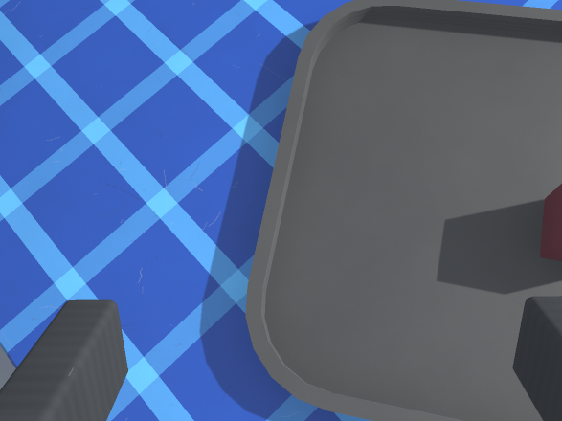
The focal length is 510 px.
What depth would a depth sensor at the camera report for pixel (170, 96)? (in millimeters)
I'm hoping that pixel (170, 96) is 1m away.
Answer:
282 millimeters
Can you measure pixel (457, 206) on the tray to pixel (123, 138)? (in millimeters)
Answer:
175 millimeters
